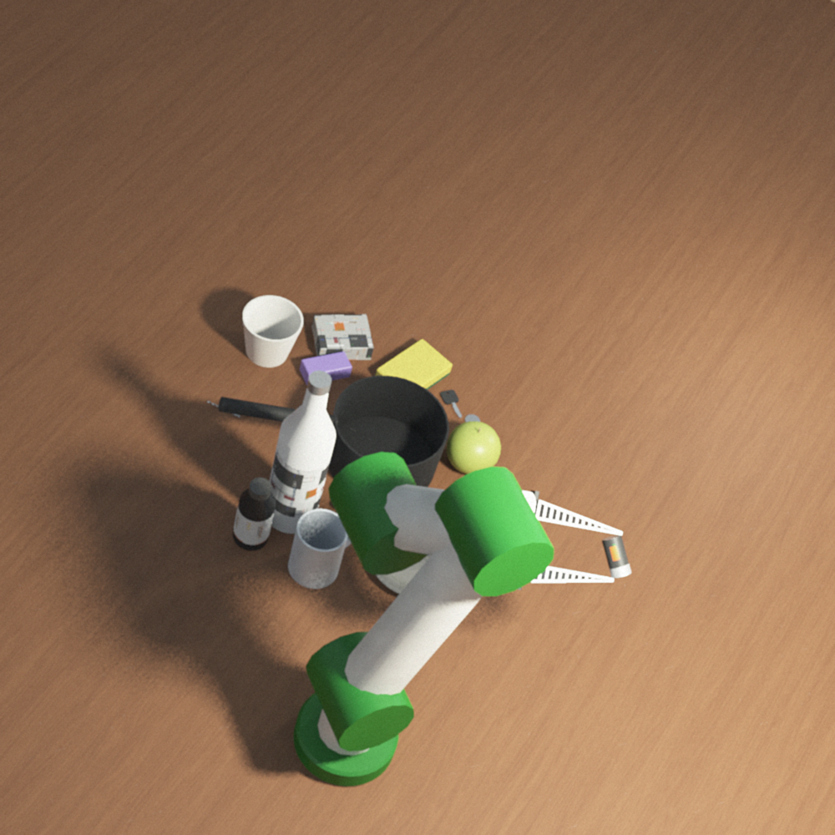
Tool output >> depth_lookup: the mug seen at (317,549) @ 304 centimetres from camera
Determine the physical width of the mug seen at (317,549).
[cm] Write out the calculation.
Depth ≈ 304.0 cm (given)
Edges: (293, 542), (342, 555)
Apparent size = √((342 − 293)² + (555 − 542)²) = 51 px
Focal length ≈ 1900 px
Physical size = depth × apparent size ÷ focal length = 304.0 × 51 ÷ 1900 = 8.2 cm
